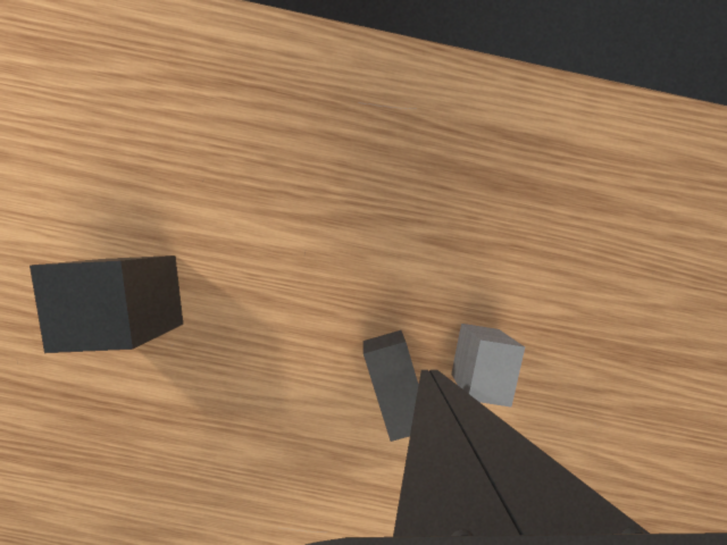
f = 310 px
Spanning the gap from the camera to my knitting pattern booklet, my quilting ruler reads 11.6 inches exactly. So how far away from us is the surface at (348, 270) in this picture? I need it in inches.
Its depth is about 7.9 inches.
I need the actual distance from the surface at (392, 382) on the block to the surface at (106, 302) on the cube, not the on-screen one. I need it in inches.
approx 6.2 inches
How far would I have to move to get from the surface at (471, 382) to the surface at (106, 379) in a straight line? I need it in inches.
9.3 inches or so.
